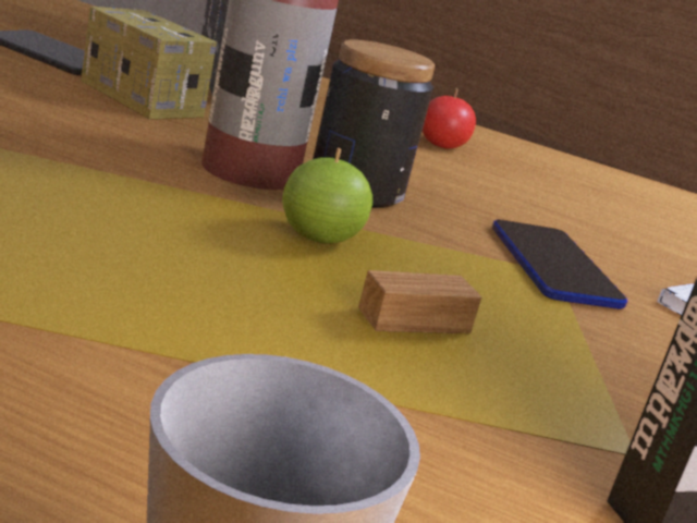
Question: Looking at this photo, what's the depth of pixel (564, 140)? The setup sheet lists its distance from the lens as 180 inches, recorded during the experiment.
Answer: 180 inches

